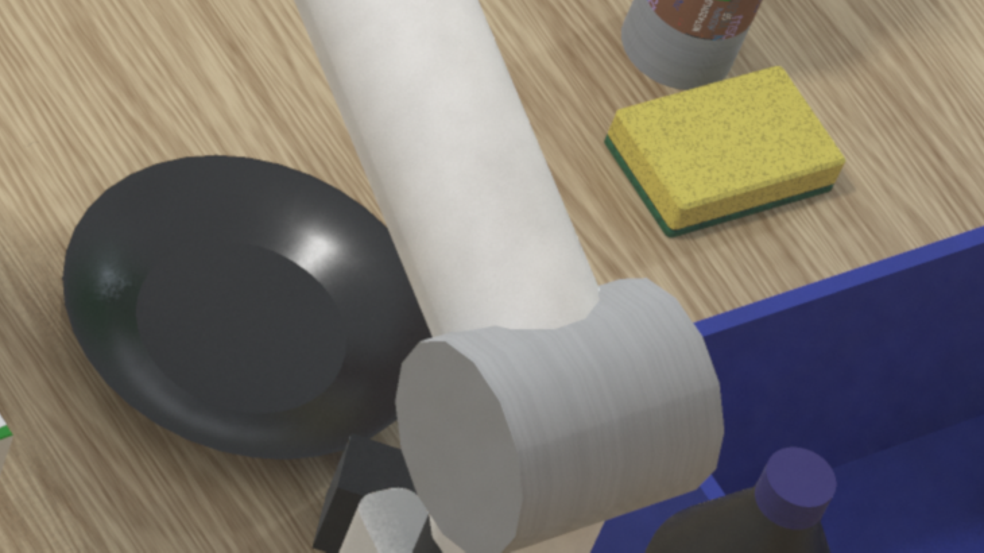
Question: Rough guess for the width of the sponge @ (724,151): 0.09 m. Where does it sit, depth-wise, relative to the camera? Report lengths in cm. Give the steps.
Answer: Physical span ≈ 7.2 cm
Opposite edges: (705, 85), (743, 216)
Span in the image = √((743 − 705)² + (216 − 85)²) = 136 px
Focal length ≈ 5580 px
Distance from the camera = focal length × physical span / span in the image = 5580 × 7.2 / 136 = 295.4 cm
